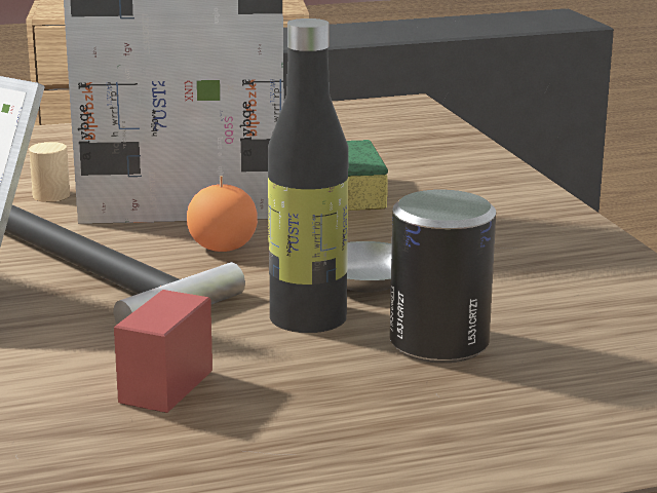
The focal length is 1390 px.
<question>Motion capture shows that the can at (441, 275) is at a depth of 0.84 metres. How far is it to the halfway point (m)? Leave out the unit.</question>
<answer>0.42</answer>
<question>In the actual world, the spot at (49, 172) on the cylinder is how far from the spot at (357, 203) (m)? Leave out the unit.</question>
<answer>0.252</answer>
